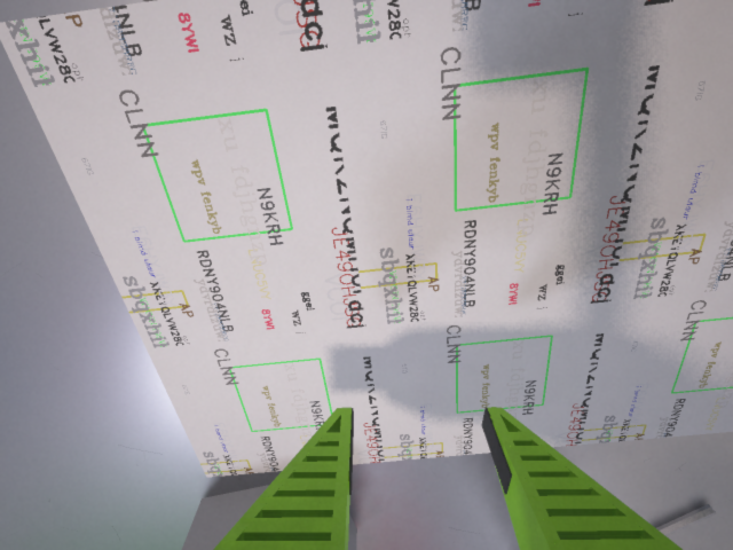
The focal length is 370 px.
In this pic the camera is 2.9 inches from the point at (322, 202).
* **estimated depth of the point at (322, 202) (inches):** 2.9
